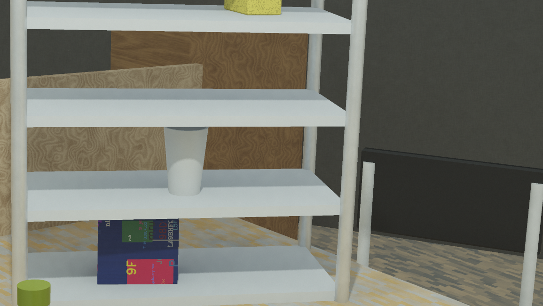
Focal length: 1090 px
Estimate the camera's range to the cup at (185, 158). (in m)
1.59

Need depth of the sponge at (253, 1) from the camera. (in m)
1.58

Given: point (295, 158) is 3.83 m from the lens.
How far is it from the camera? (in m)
3.83

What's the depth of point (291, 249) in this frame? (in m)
1.77

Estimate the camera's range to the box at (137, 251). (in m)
1.57

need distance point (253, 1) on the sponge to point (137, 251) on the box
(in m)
0.39

